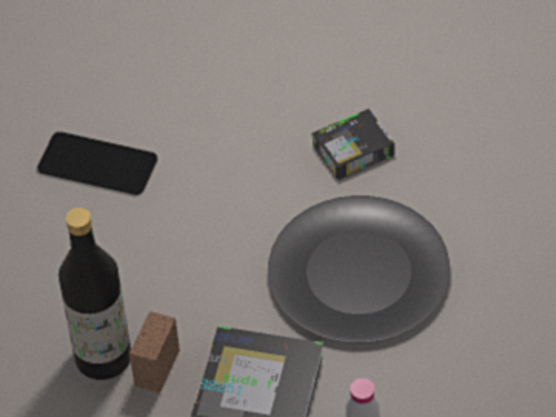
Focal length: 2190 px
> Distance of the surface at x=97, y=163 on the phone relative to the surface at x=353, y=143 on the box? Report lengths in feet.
1.2
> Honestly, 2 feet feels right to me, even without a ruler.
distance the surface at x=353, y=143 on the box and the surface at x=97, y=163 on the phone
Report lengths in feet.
1.2
